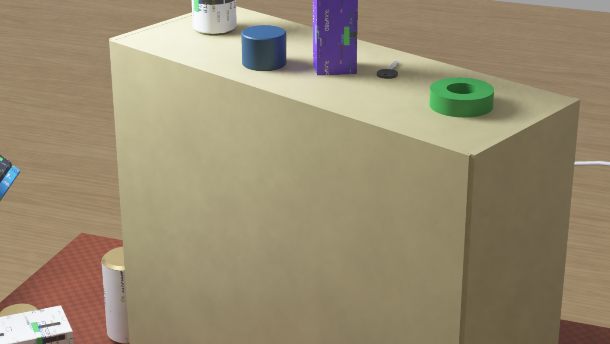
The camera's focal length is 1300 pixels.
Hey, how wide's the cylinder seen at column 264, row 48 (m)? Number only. 0.05
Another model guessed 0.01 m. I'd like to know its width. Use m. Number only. 0.05
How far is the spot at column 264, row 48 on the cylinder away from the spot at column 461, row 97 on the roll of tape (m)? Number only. 0.24
